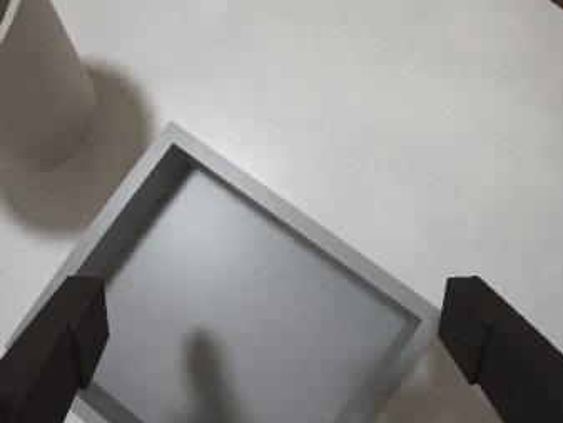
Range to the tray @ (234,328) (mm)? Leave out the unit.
180
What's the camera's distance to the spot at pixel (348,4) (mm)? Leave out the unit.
205
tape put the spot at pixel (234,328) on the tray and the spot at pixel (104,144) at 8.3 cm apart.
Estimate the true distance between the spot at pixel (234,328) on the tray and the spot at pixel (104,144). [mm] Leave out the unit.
83
